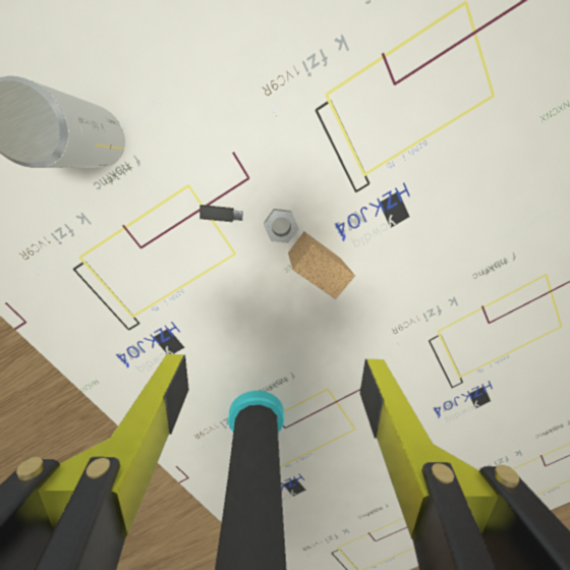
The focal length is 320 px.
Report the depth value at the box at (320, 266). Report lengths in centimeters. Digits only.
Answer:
35.4
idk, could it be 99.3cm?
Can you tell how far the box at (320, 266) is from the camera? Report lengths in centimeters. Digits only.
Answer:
35.4
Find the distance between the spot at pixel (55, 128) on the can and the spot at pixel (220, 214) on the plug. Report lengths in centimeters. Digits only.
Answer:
17.9
